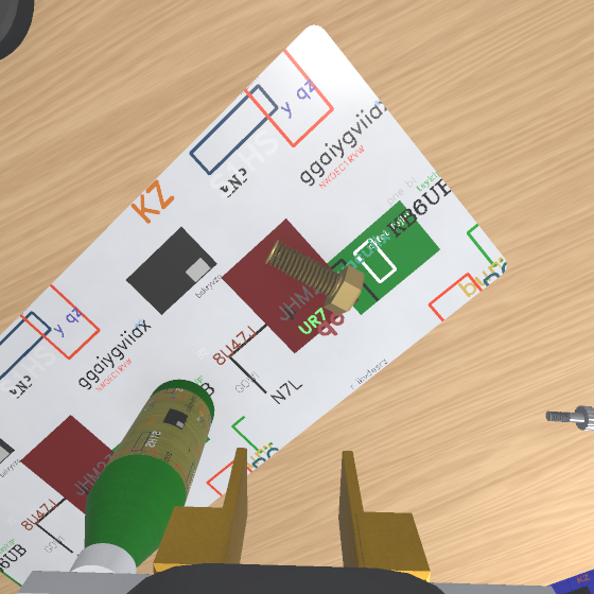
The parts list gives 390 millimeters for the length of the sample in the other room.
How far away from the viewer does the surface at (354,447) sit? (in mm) The range from the camera to the surface at (354,447) is 391 millimeters.
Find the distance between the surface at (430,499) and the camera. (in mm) The surface at (430,499) sits 405 millimeters from the camera.
